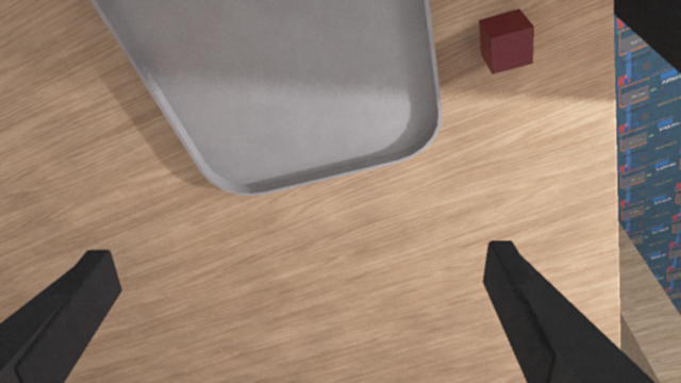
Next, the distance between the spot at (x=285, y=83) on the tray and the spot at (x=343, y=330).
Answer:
It's about 40.4 centimeters.
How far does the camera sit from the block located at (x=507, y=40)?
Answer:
Maybe 32.9 centimeters.
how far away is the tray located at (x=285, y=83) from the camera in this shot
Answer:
37 centimeters, roughly.
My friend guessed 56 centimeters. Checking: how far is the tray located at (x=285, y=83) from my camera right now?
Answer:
Roughly 37 centimeters.
